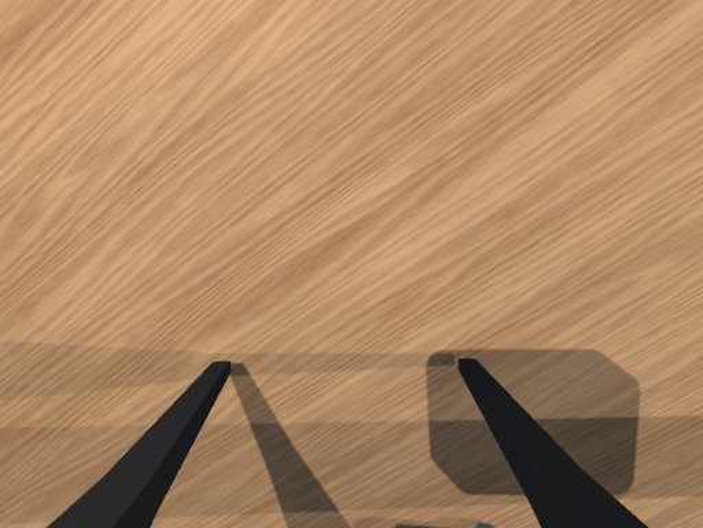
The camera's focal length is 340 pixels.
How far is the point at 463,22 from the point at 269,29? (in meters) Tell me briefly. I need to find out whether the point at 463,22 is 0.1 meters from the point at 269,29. They're about 0.071 meters apart.
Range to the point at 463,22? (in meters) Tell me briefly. Maybe 0.123 meters.
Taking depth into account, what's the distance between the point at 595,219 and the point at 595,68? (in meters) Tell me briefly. The distance is about 0.057 meters.
